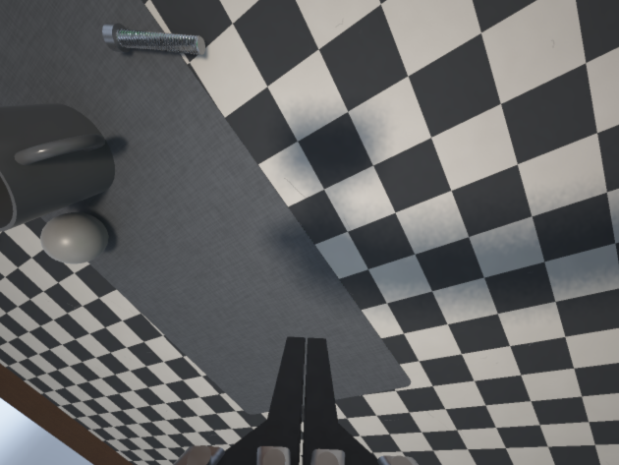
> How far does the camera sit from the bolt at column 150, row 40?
7.9 inches.
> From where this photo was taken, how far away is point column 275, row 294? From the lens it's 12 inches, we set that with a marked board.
12 inches.
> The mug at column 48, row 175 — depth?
8.3 inches.
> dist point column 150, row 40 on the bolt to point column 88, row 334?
17.7 inches.
